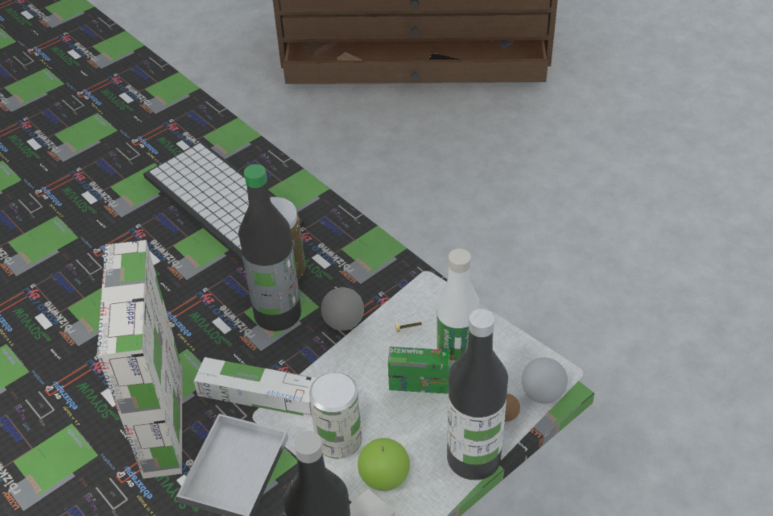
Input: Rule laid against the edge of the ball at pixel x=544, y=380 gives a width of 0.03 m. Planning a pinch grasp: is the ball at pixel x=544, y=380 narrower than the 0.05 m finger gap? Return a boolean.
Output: true
